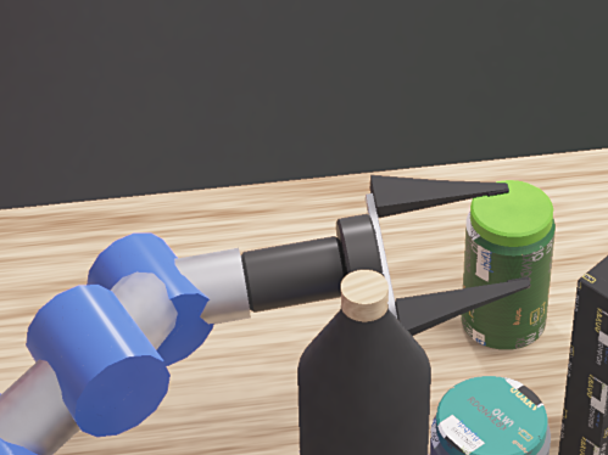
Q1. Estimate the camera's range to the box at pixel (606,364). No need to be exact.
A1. Estimated at 138 centimetres.

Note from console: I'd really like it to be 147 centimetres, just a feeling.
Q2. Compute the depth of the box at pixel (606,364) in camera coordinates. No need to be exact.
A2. Depth: 138 centimetres.

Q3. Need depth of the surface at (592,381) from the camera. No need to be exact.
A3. About 141 centimetres from the camera.

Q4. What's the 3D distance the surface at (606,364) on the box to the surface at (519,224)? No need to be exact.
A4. About 16 centimetres, straight-line.

